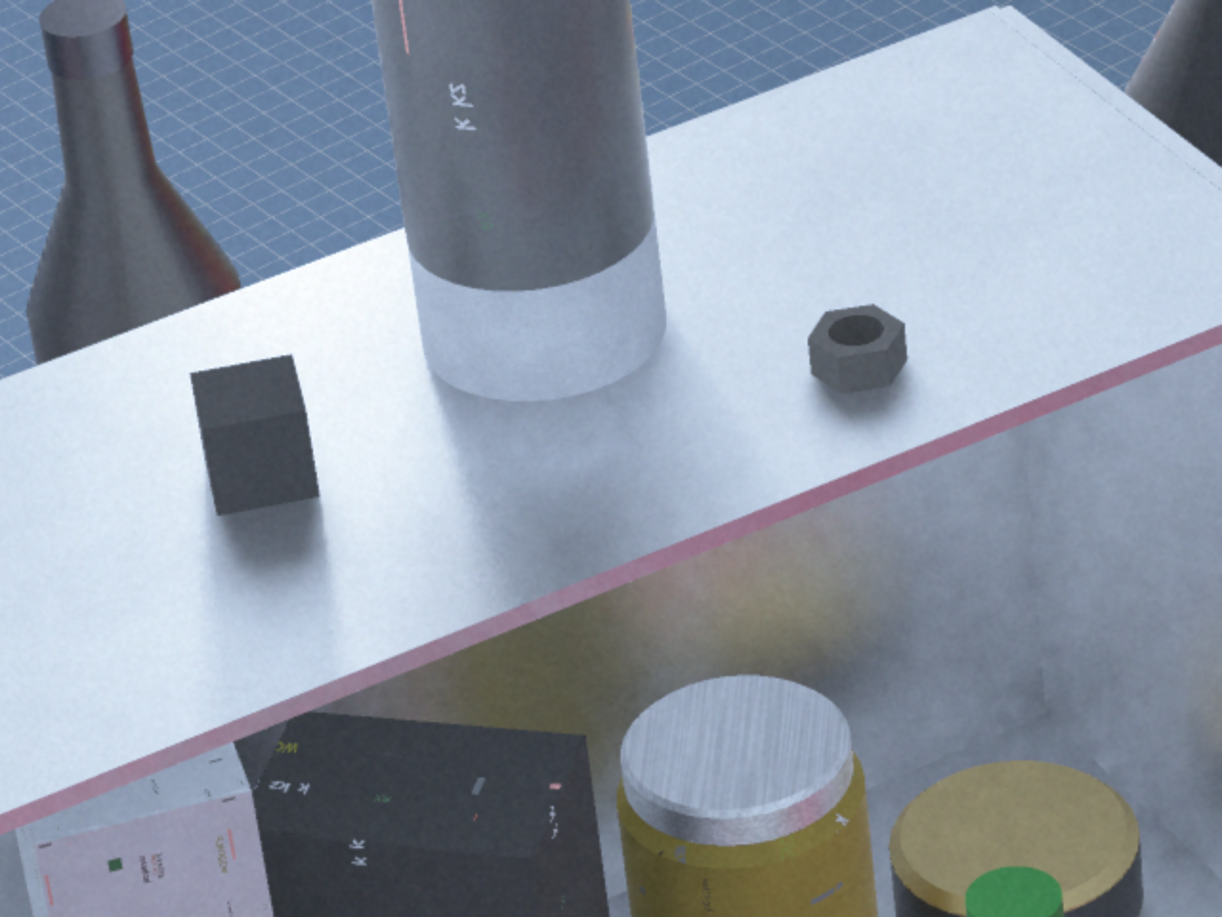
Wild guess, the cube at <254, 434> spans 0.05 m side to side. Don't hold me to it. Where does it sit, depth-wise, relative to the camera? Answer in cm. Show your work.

Real size ~ 3.2 cm
Edges: (203, 444), (309, 424)
Size in the image = sqrt((309 - 203)**2 + (444 - 424)**2) = 108 px
Focal length ~ 5880 px
Depth = focal length * real size / size in the image = 5880 * 3.2 / 108 = 174.2 cm
